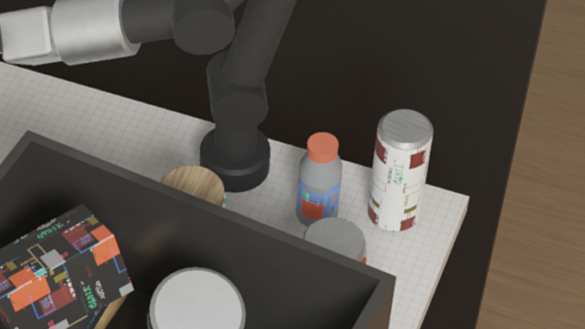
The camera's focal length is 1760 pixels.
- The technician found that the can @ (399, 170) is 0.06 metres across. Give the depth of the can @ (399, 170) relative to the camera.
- The z-distance from the camera to the can @ (399, 170) is 2.02 metres.
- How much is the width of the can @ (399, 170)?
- The width across the can @ (399, 170) works out to 0.06 metres.
